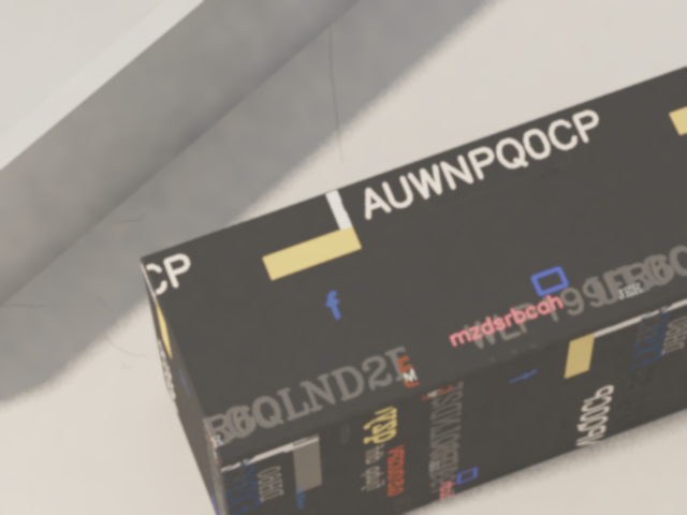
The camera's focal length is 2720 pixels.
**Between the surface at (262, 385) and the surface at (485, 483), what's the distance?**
approx. 4.4 inches

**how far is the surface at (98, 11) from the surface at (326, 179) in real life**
approx. 3.7 inches

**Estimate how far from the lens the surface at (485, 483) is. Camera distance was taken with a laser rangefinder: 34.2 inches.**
34.2 inches

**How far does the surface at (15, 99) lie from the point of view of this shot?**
approx. 36.5 inches

